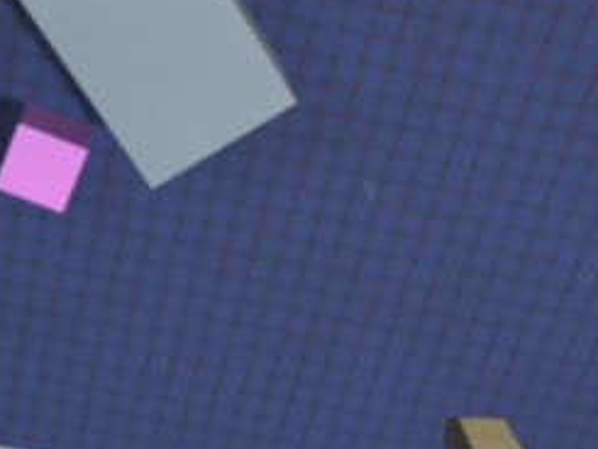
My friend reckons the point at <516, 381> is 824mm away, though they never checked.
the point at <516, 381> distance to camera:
472mm
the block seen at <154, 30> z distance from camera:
330mm
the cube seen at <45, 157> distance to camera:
373mm
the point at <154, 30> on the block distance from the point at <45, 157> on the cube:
75mm
